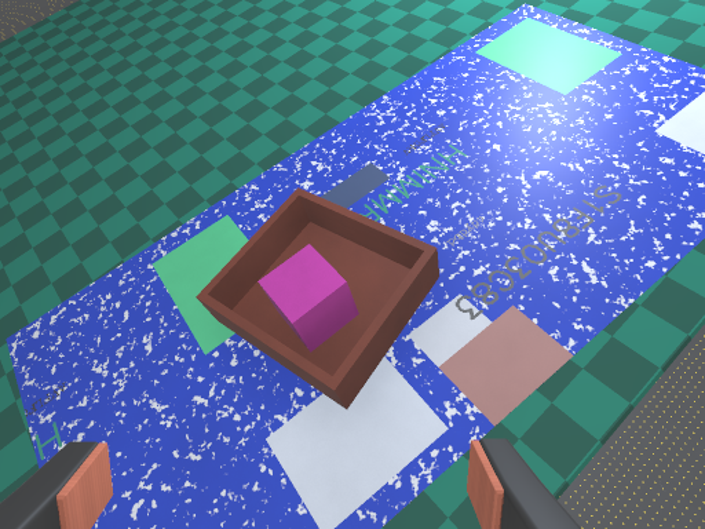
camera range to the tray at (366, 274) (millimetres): 343
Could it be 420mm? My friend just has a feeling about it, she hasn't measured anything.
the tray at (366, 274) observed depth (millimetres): 343
